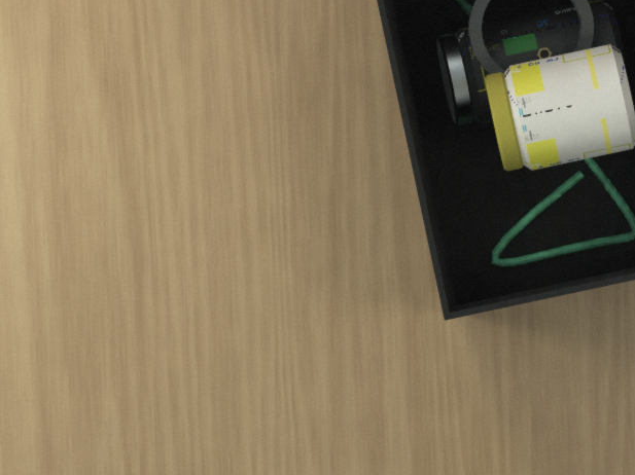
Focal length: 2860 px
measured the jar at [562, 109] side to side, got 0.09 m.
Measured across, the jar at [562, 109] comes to 0.09 m.
